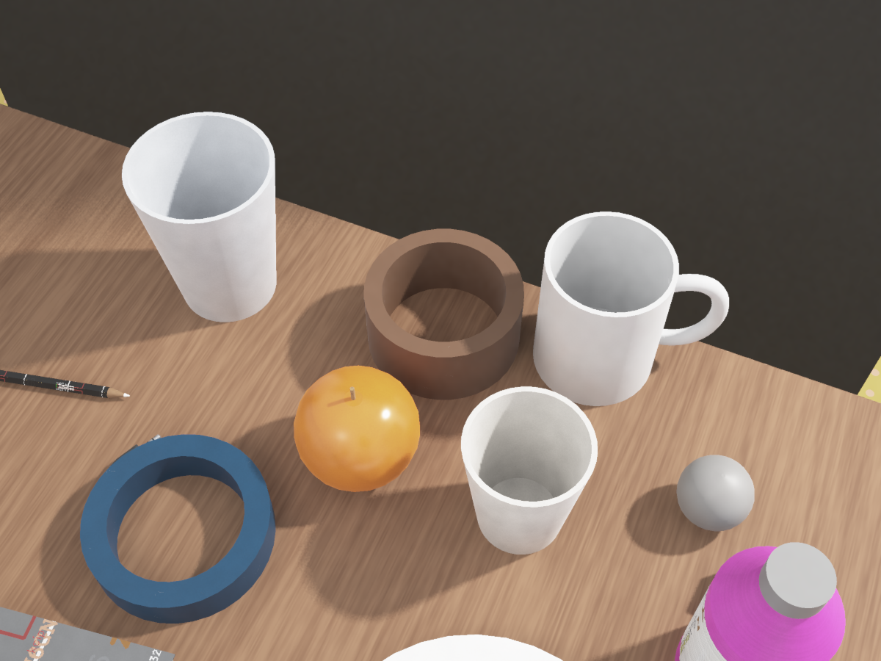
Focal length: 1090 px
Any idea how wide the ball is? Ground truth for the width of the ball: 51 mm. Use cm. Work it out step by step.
True size = 5.1 cm, as given
There's nothing to calculate: the width is 5.1 cm.
